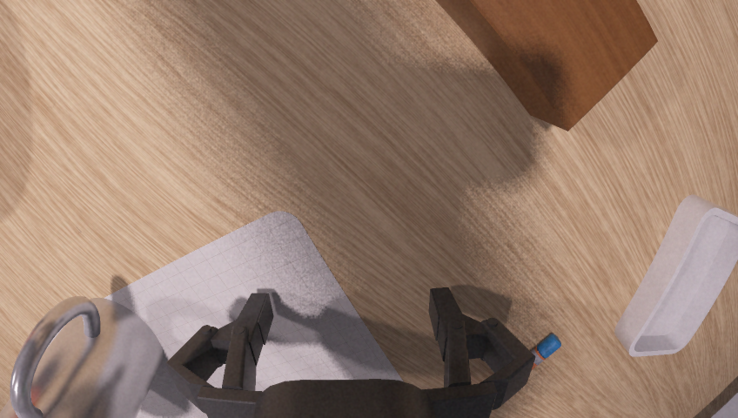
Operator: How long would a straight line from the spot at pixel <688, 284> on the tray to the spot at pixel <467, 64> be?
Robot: 22.5 centimetres
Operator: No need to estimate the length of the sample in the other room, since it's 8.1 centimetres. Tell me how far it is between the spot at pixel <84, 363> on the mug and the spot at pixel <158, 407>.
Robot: 11.3 centimetres
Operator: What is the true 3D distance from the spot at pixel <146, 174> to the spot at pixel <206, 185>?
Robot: 3.2 centimetres
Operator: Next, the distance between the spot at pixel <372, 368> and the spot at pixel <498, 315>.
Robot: 7.8 centimetres
